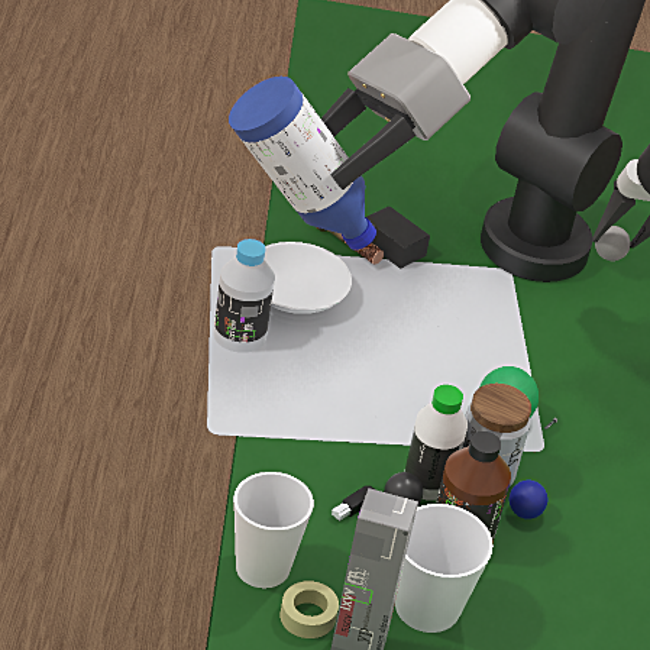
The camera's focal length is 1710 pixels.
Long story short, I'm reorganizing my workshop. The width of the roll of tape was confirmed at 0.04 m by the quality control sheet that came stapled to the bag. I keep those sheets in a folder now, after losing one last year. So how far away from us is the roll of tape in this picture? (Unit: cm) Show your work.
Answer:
True size = 4.0 cm (as stated)
Opposite edges: (281, 609), (338, 609)
Apparent size = 338 − 281 = 57 px
Distance from the camera = focal length × true size ÷ apparent size = 1710 × 4.0 ÷ 57 = 120.0 cm
